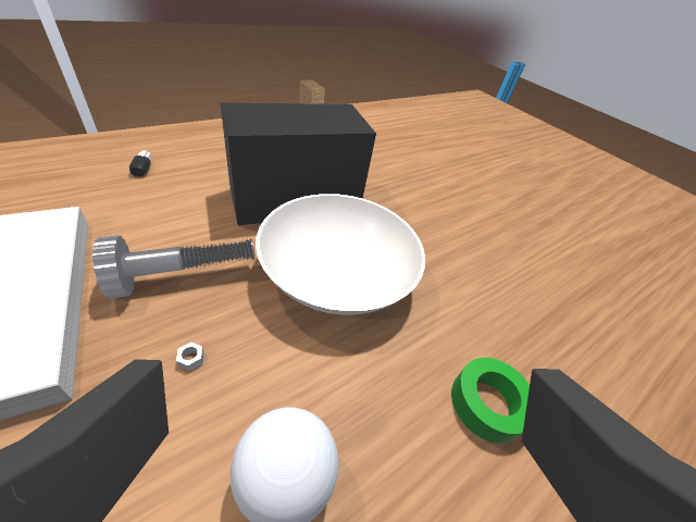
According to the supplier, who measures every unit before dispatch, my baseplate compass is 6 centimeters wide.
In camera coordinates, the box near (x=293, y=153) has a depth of 31.6 centimeters.
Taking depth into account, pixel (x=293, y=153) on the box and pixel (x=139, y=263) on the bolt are 15.9 centimeters apart.
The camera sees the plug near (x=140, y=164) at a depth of 38 centimeters.
